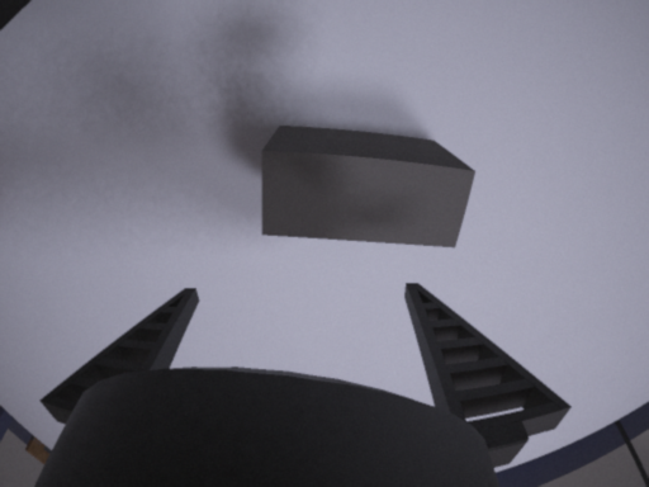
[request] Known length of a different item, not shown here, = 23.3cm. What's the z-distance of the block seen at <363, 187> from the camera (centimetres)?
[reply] about 15.2cm
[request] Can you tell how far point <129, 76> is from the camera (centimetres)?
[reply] about 17.9cm
